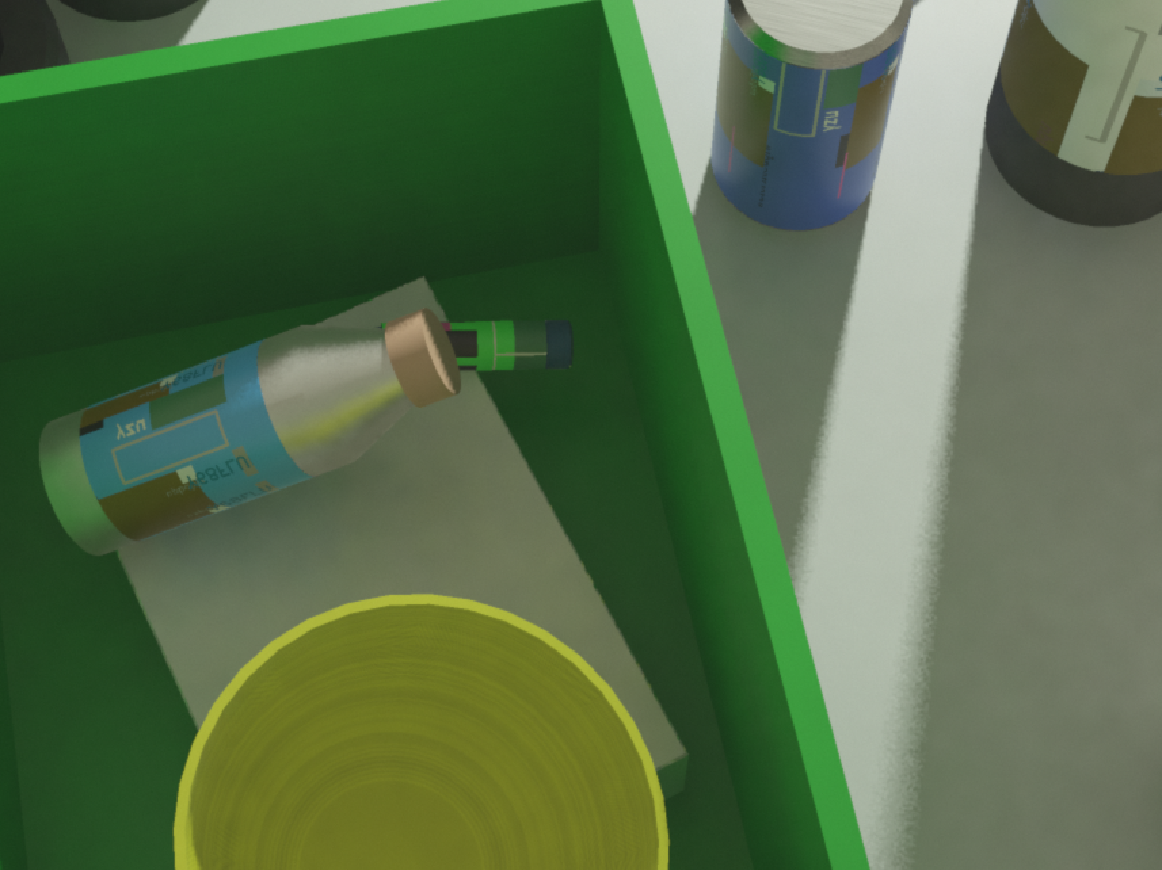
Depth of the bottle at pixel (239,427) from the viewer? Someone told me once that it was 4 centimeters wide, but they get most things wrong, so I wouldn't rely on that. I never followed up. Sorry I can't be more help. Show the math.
Actual size ≈ 4.6 cm
Edges: (225, 355), (275, 490)
Size in pixels = √((275 - 225)² + (490 - 355)²) = 144 px
Focal length ≈ 2260 px
Distance from the camera = focal length × actual size / size in pixels = 2260 × 4.6 / 144 = 72.2 cm
